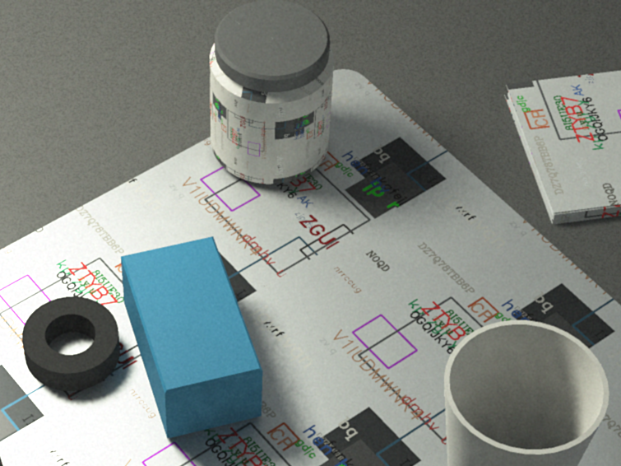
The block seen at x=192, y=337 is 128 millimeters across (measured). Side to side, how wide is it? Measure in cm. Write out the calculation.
True size ≈ 12.8 cm (from the question)
No estimate is needed, so the answer is 12.8 cm.
